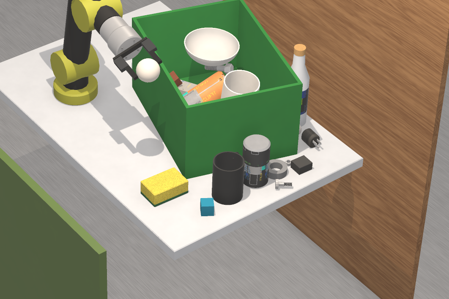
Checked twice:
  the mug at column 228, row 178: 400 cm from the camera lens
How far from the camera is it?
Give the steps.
Distance = 400.0 cm (as stated)
No estimate is needed, so the answer is 400.0 cm.
